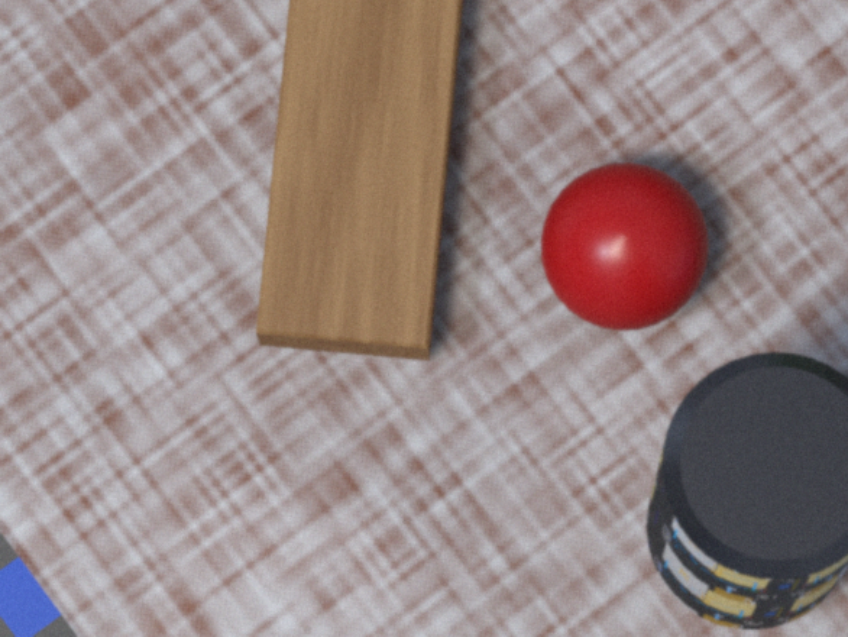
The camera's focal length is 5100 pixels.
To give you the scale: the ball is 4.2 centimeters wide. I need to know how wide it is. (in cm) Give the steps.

Physical size ~ 4.2 cm (given)
There's nothing to calculate: the width is 4.2 cm.
